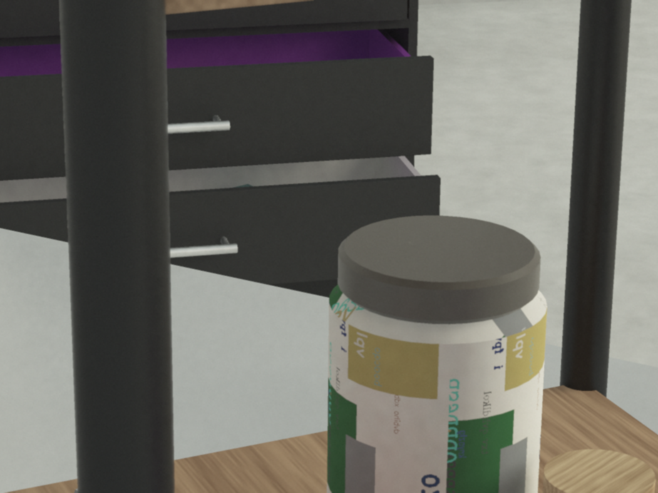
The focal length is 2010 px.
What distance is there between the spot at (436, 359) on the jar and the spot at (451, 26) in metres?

3.468

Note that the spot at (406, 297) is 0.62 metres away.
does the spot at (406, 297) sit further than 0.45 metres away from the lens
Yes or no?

Yes

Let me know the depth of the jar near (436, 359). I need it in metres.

0.622

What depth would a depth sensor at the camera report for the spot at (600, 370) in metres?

0.821

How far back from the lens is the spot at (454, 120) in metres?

3.245

